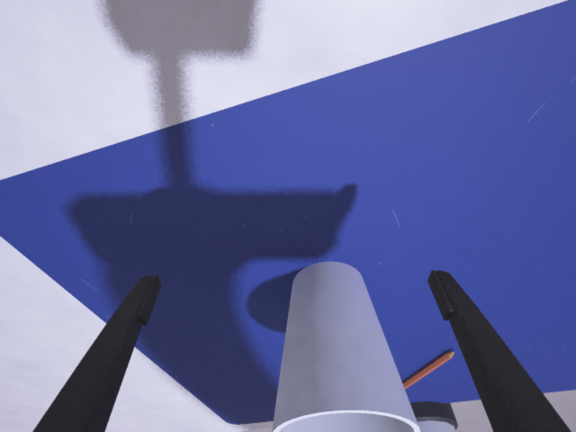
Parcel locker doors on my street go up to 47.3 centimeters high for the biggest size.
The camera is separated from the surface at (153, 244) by 22.9 centimeters.
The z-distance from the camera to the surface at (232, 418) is 45 centimeters.
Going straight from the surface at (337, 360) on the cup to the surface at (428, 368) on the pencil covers 22.2 centimeters.
